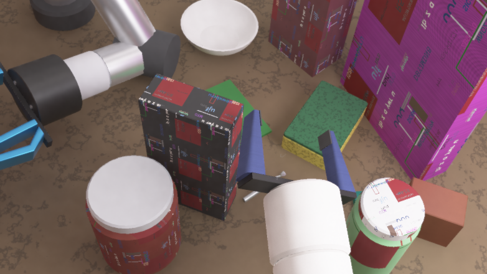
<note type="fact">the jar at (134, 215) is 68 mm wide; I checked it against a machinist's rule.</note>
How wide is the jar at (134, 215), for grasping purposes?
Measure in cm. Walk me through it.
Actual size ≈ 6.8 cm (your figure)
There's nothing to calculate: the width is 6.8 cm.
